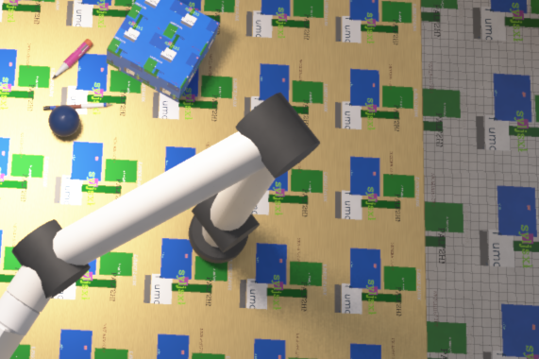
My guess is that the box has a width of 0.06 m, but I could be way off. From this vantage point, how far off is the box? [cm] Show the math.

Physical size ≈ 15.7 cm
Endpoints: (124, 21), (200, 64)
Size in pixels = √((200 - 124)² + (64 - 21)²) = 87 px
Focal length ≈ 1340 px
Depth = focal length · physical size / size in pixels = 1340 · 15.7 / 87 = 241.8 cm
